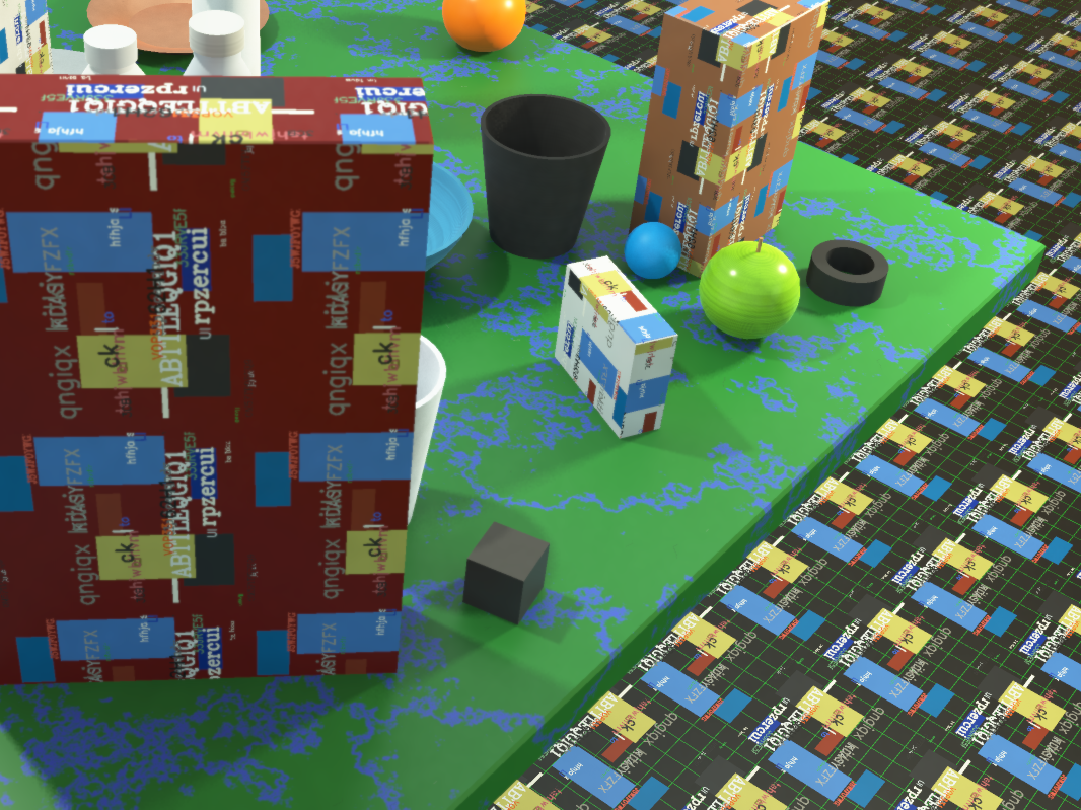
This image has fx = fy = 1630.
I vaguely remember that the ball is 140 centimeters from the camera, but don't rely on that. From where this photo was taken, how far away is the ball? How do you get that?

Real size ≈ 3.6 cm
Endpoints: (625, 250), (680, 250)
Size in pixels = 680 - 625 = 55 px
Depth = focal length * real size / size in pixels = 1630 * 3.6 / 55 = 106.7 cm
